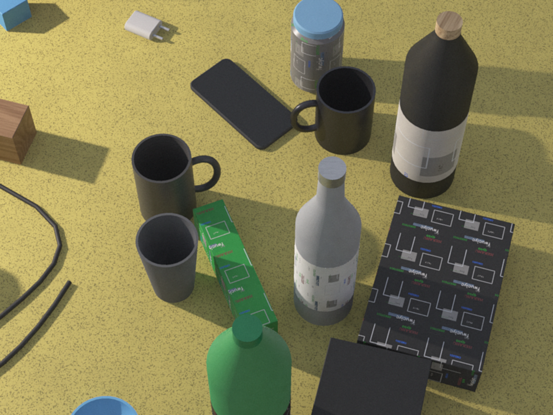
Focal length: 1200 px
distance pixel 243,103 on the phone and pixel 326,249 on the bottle 40.1 cm.
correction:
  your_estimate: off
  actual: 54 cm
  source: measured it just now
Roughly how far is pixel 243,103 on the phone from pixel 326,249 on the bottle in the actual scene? 54 cm.
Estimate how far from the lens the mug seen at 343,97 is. 224.1 cm.
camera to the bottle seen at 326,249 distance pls 181.9 cm.
